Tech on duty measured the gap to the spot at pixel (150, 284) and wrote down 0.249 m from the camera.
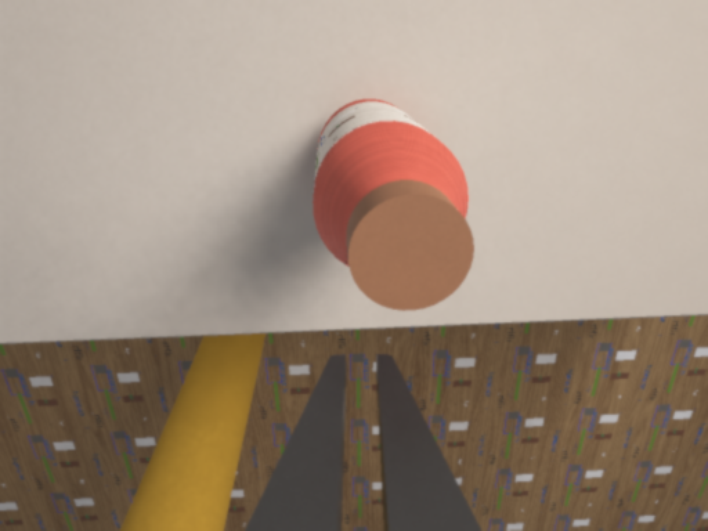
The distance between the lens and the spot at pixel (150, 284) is 0.249 m.
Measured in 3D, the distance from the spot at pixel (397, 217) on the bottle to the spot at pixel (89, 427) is 1.208 m.
